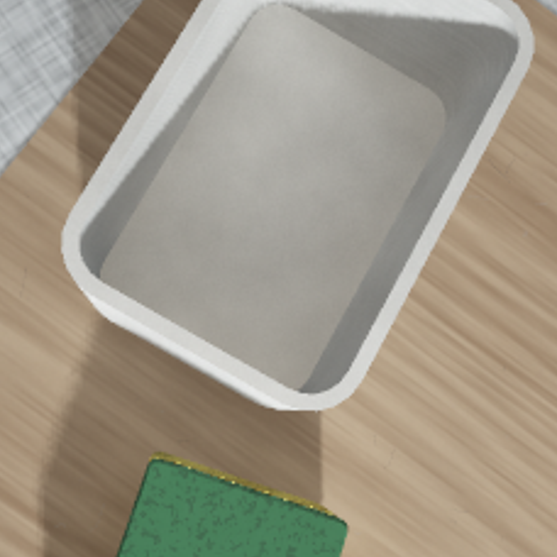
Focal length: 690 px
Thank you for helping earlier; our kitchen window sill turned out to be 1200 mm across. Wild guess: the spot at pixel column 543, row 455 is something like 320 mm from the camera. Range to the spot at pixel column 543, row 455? Looks like 248 mm.
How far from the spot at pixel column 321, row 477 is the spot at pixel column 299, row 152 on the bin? That's roughly 114 mm.
